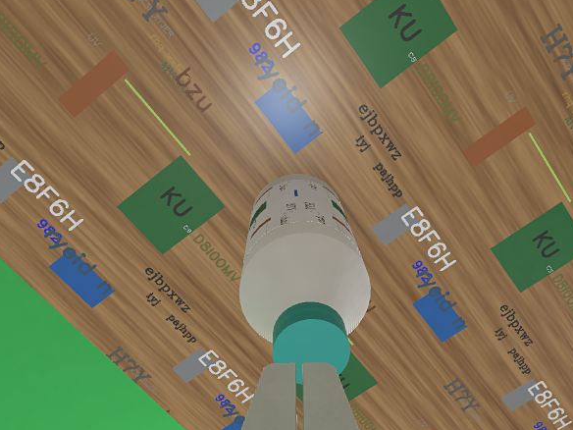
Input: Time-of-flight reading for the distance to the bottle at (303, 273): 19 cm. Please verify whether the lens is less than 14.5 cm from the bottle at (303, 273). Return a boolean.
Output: false
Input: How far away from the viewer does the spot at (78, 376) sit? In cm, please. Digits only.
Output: 102.3
